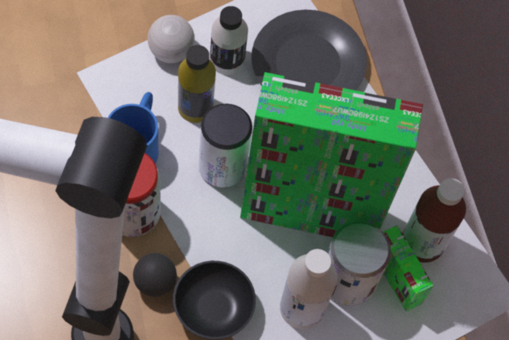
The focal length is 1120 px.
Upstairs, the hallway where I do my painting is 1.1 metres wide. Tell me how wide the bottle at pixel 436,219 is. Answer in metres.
0.06 metres
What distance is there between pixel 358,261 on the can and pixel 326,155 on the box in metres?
0.15 metres
